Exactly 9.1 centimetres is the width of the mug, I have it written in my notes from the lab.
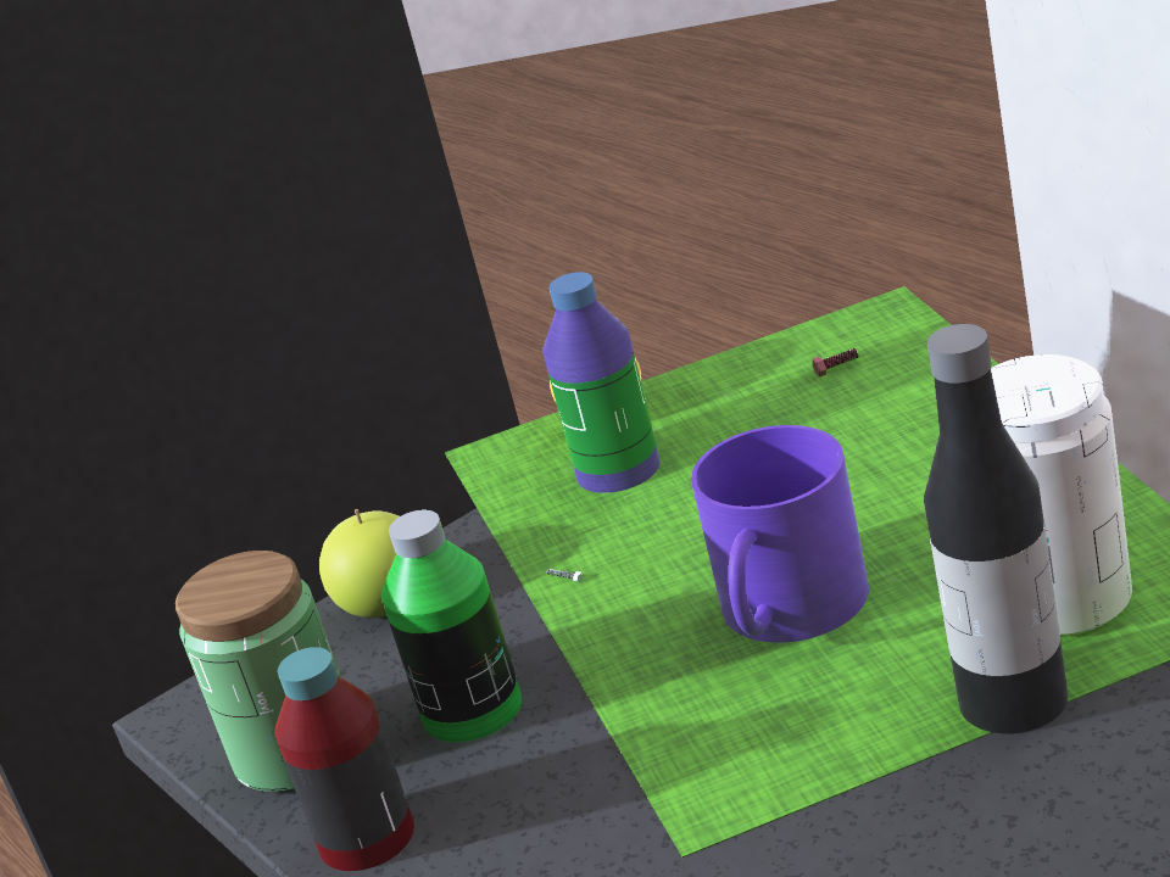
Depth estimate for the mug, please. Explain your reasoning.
Physical size: about 9.1 cm (from the question)
Edge pixels: (707, 548), (855, 519)
Size in the image = sqrt((855 - 707)^2 + (548 - 519)^2) = 151 px
Focal length: about 2130 px
Distance = focal length * physical size / size in the image = 2130 * 9.1 / 151 = 128.4 cm
